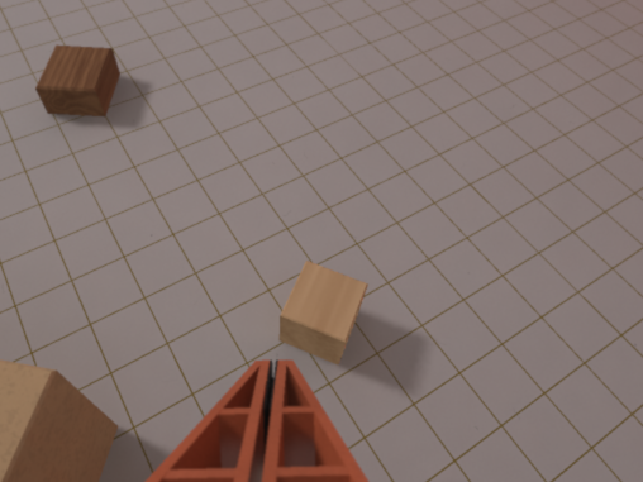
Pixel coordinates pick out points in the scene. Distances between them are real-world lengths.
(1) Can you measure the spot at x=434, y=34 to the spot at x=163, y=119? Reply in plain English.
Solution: Measured point to point, the spot at x=434, y=34 and the spot at x=163, y=119 are 181 mm apart.
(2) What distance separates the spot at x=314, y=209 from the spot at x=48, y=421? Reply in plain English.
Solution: The vector from the spot at x=314, y=209 to the spot at x=48, y=421 has a length of 146 mm.
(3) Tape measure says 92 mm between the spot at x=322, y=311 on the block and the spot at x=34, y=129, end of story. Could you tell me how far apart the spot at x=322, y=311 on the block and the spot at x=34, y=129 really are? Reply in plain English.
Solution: Measured in 3D, the distance from the spot at x=322, y=311 on the block to the spot at x=34, y=129 is 92 mm.
